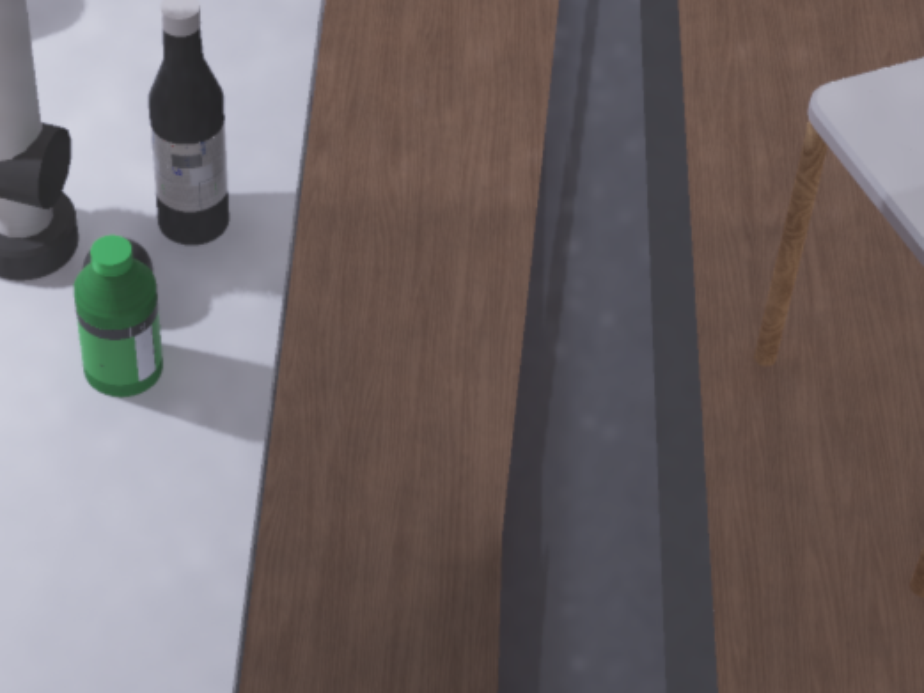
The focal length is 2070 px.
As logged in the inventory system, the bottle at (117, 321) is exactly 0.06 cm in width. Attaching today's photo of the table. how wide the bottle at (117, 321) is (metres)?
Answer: That 0.06 cm doesn't fit this picture. I'd estimate 0.06 m.
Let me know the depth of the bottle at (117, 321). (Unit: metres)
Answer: Estimated at 1.53 m.
